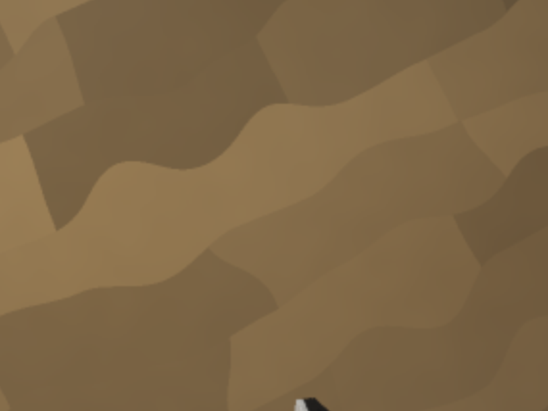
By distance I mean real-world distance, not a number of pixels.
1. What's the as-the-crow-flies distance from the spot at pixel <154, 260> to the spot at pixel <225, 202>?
About 44 mm
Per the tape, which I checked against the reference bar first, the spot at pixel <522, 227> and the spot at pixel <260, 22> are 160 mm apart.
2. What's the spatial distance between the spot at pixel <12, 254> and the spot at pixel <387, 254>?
About 174 mm
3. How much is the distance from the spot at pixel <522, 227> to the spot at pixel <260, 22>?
160 mm
